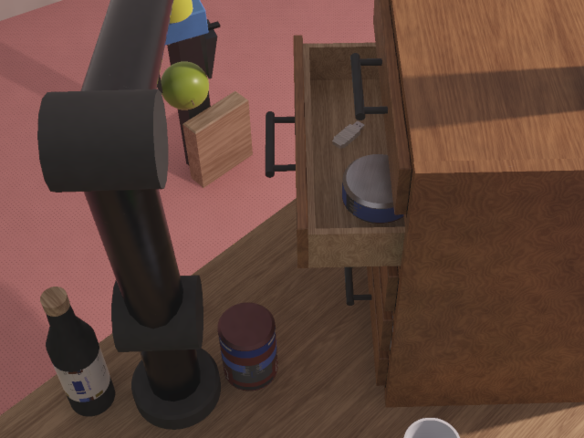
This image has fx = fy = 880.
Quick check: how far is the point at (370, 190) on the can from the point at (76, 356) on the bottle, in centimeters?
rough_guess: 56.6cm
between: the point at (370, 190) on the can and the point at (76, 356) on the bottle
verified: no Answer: approx. 40.5cm
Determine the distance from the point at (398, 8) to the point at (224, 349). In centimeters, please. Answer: approx. 47.6cm
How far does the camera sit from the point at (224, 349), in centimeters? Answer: approx. 113.3cm
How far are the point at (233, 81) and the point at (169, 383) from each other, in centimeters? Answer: approx. 203.2cm
